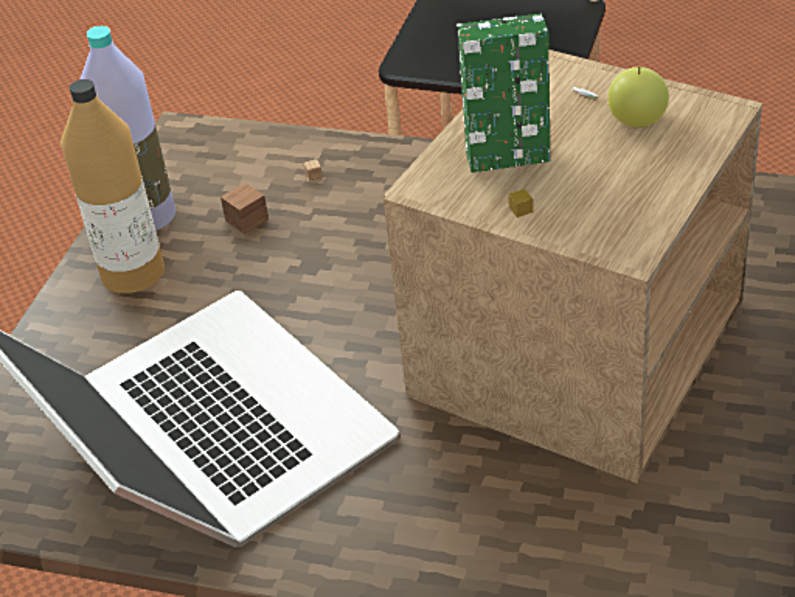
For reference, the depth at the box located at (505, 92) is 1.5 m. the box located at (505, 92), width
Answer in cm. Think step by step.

Depth = 150.0 cm (given)
Edges: (463, 96), (549, 90)
Span in pixels = √((549 − 463)² + (96 − 90)²) = 86 px
Focal length ≈ 1390 px
True span = depth × span in pixels ÷ focal length = 150.0 × 86 ÷ 1390 = 9.3 cm
